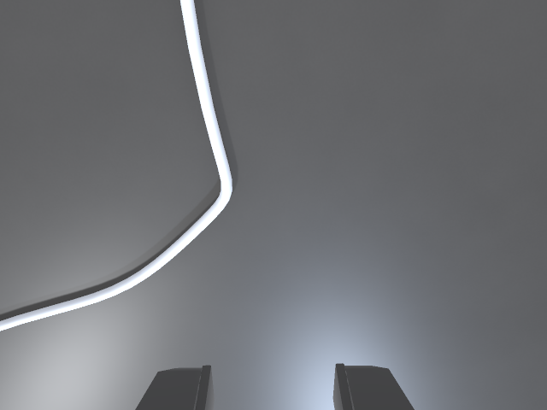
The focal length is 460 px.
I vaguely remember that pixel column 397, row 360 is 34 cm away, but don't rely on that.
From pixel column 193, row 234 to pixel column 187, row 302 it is 4 cm.
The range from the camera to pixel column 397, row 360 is 24 cm.
